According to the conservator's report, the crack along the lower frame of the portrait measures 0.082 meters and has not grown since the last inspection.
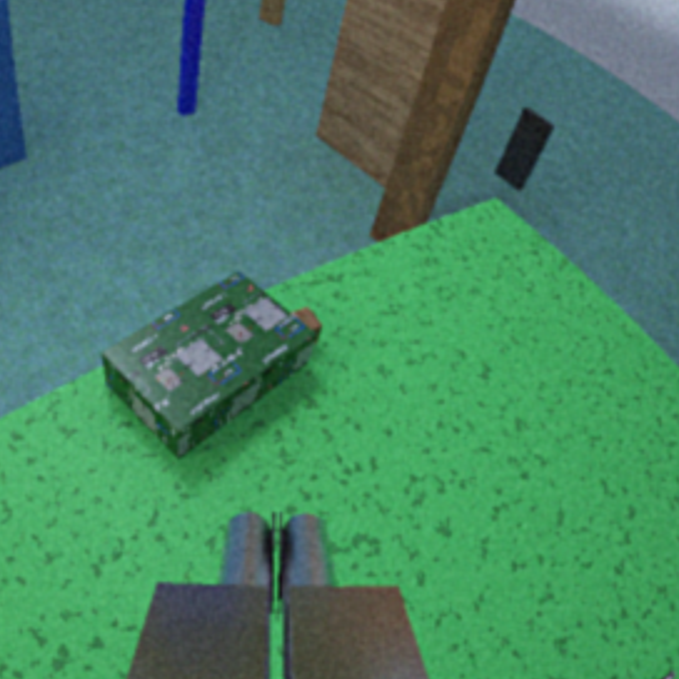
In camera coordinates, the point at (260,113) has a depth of 2.129 meters.
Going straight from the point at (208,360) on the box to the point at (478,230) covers 0.356 meters.
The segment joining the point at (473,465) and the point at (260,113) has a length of 1.995 meters.
